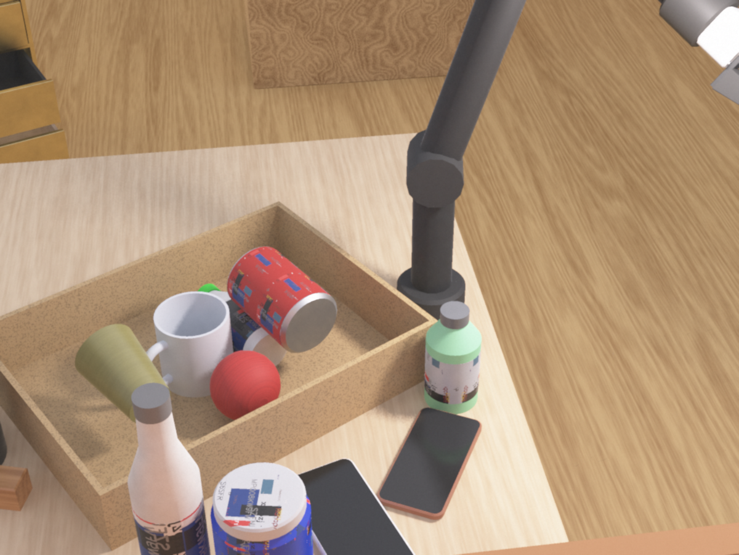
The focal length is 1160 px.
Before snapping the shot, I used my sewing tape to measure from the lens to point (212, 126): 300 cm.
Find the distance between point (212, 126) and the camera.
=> 300 cm
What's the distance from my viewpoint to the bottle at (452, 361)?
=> 119.4 cm
